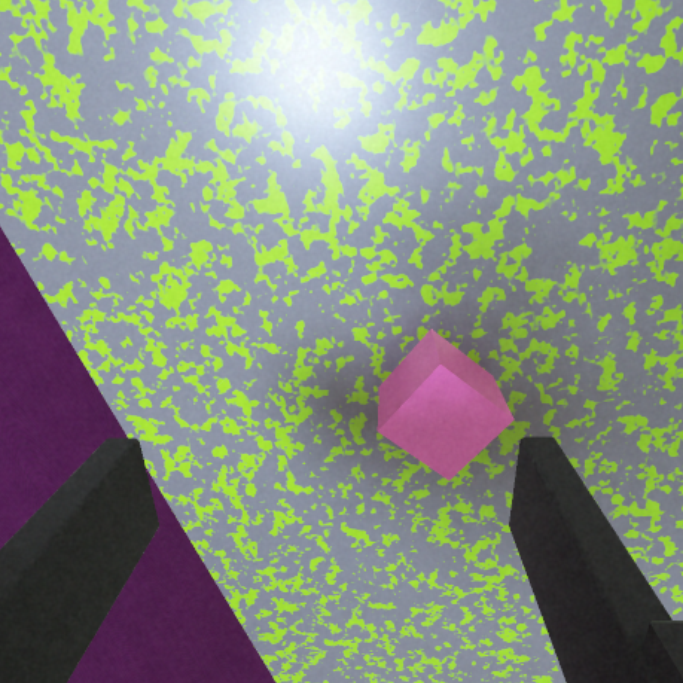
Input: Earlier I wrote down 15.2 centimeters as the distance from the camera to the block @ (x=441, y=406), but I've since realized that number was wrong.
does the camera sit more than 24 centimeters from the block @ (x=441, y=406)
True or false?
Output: false
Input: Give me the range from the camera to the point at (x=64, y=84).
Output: 18.1 centimeters from the camera.
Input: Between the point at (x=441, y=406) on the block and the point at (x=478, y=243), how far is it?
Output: Somewhere around 7.2 centimeters.
